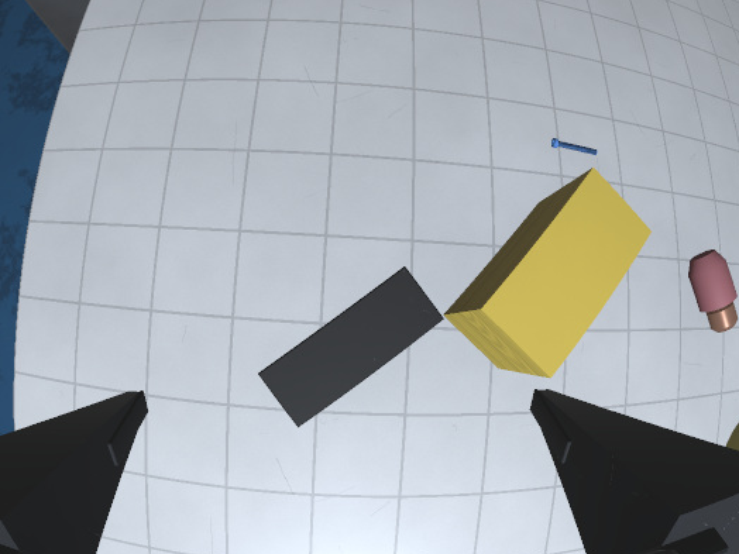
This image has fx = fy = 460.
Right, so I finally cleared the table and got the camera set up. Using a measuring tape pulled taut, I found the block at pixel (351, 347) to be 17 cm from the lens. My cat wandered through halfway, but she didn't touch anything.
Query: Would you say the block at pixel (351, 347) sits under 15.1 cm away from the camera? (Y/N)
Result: N.
